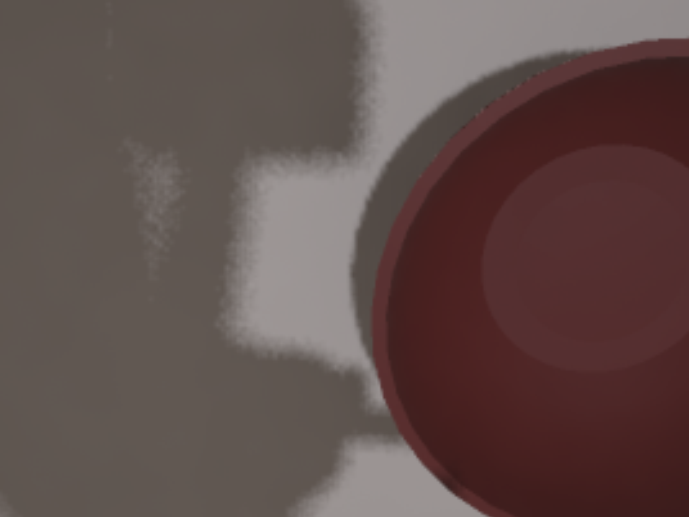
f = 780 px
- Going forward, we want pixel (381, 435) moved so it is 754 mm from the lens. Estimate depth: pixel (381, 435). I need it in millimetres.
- About 213 mm
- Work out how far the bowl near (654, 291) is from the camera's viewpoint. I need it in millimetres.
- About 189 mm
